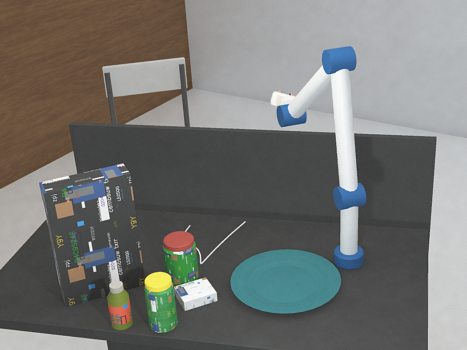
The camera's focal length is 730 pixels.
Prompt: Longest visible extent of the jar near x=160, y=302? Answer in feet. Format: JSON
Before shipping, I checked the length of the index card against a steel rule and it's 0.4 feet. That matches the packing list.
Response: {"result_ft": 0.4}

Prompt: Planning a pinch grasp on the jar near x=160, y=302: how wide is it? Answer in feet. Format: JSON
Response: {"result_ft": 0.2}

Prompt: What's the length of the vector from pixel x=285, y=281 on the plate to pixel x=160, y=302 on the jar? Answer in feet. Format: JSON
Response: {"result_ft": 1.1}

